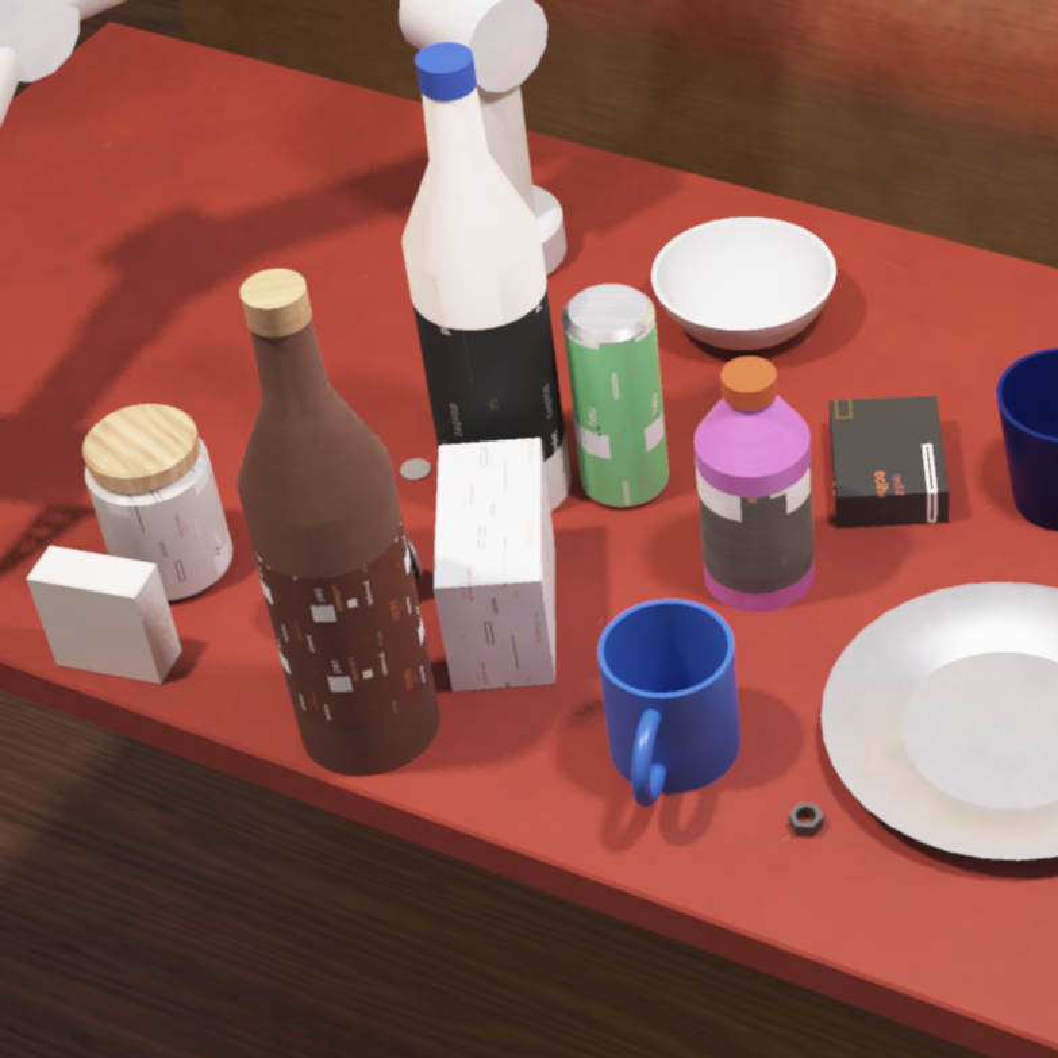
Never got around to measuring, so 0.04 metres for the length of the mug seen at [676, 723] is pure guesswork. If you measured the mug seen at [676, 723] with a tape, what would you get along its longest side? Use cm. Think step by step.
Distance ≈ 128.7 cm
Endpoints: (659, 599), (683, 793)
Size in pixels = √((683 - 659)² + (793 - 599)²) = 195 px
Focal length ≈ 2420 px
Physical size = distance × size in pixels / focal length = 128.7 × 195 / 2420 = 10.4 cm
